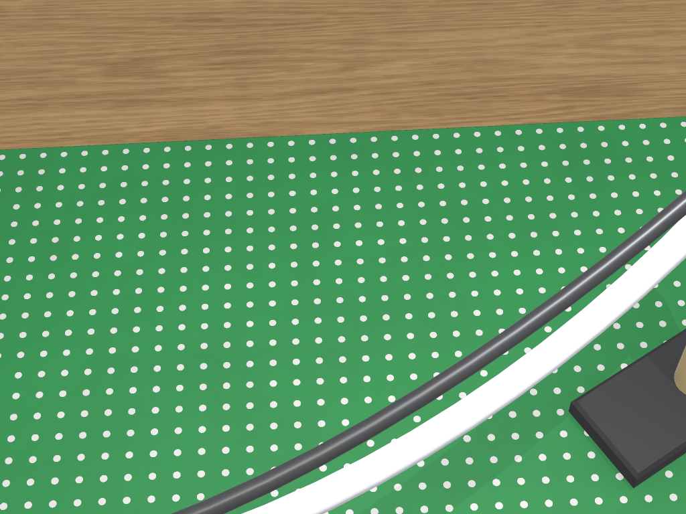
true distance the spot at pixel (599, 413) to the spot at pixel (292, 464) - 11 inches
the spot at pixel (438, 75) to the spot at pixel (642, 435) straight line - 45 inches
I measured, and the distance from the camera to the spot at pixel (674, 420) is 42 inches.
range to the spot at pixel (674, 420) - 42 inches
